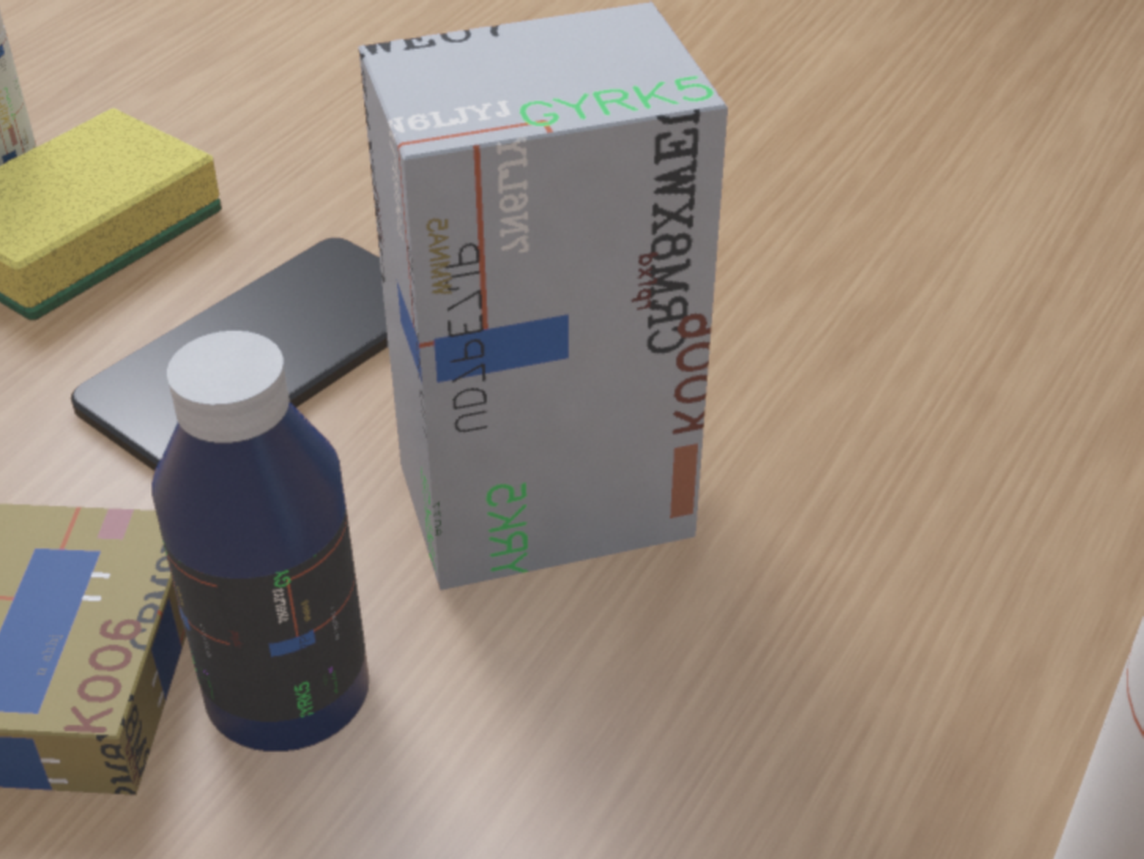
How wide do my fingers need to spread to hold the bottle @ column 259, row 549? 0.05 m
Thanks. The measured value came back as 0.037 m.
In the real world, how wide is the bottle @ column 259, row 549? 0.037 m
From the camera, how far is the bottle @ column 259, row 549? 0.31 m
